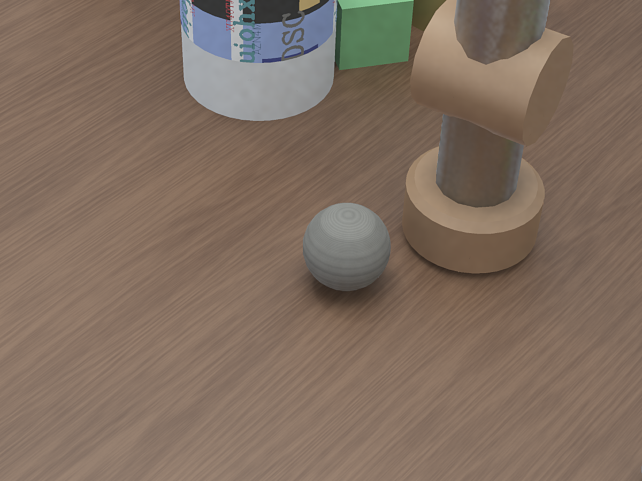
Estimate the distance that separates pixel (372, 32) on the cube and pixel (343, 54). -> ~2.2cm.
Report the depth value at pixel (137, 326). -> ~62.7cm.
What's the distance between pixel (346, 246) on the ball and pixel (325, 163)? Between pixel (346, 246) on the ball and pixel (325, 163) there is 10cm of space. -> 10cm.
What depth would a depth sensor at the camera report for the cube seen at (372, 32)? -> ~70.3cm.
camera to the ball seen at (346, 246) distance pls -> ~56.7cm.
